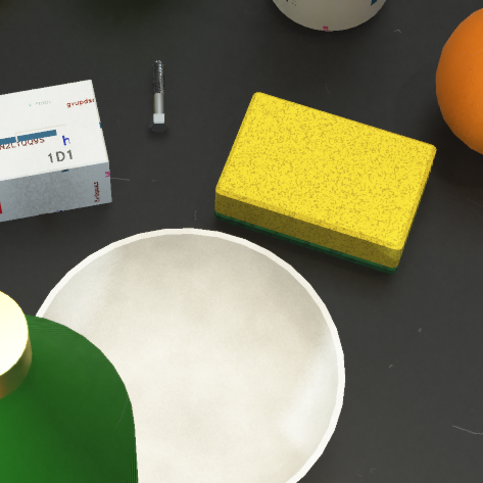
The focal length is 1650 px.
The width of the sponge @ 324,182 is 0.067 m.
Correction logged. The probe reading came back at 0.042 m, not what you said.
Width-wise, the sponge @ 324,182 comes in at 0.042 m.
